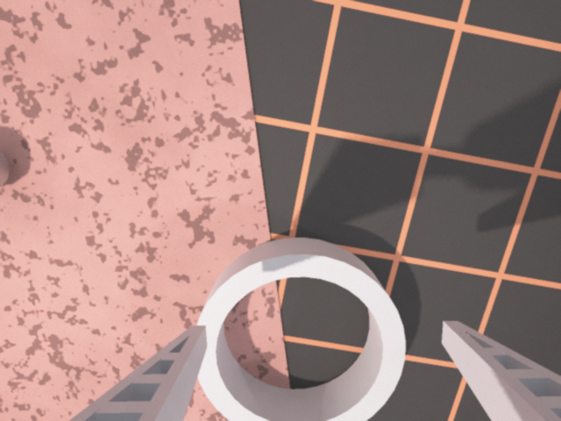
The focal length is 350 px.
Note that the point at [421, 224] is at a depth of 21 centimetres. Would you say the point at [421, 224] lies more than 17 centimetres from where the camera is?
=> Yes.
